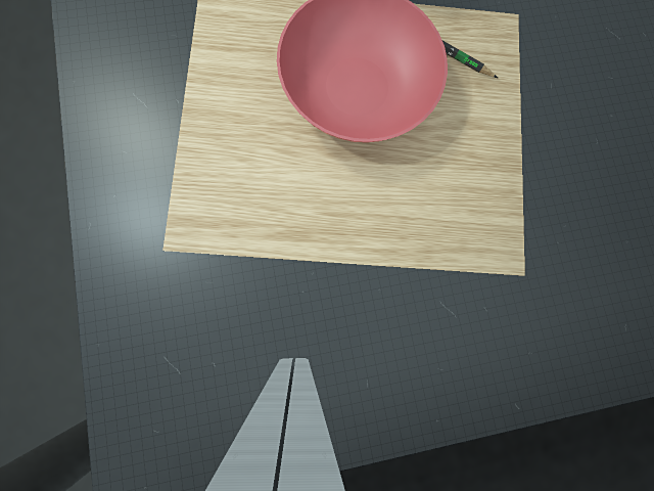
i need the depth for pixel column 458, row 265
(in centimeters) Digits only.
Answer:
35.7
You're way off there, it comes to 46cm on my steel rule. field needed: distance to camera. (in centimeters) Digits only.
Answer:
46
